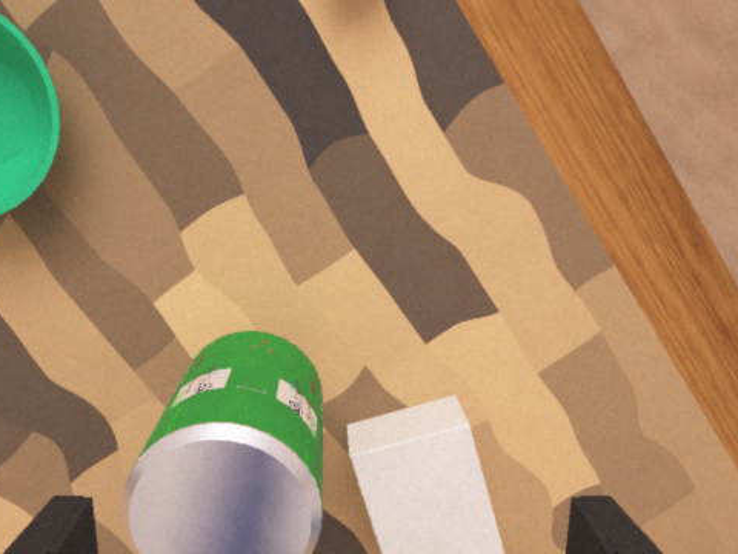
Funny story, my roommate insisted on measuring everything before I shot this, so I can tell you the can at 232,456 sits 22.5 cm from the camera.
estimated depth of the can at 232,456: 22.5 cm
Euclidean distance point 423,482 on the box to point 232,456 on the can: 13.3 cm
